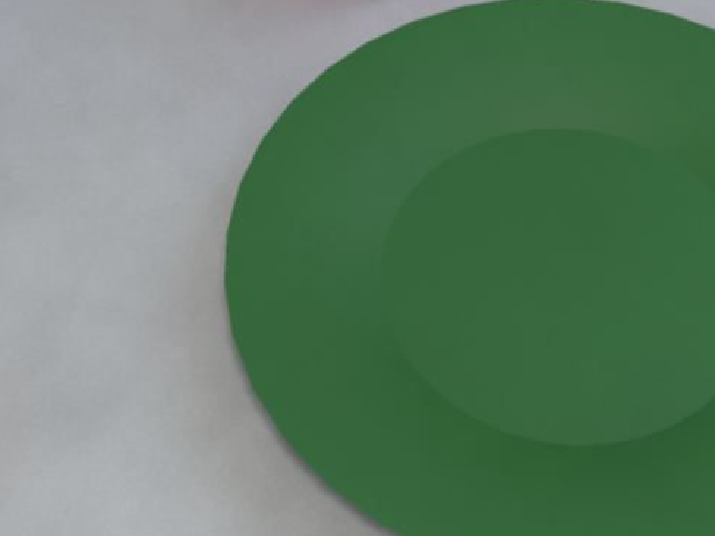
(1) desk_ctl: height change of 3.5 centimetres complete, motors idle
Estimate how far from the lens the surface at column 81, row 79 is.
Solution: 29.9 centimetres
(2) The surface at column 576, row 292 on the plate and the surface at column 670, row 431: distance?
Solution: 3.6 centimetres
